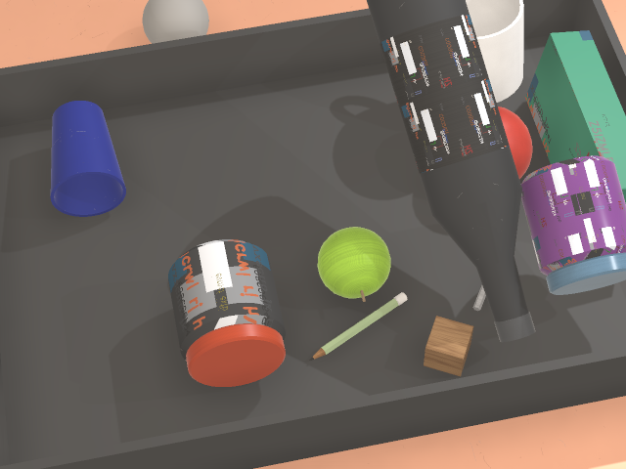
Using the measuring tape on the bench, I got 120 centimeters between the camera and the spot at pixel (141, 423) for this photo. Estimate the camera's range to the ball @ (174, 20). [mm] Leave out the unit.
1388

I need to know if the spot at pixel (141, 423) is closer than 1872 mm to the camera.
Yes

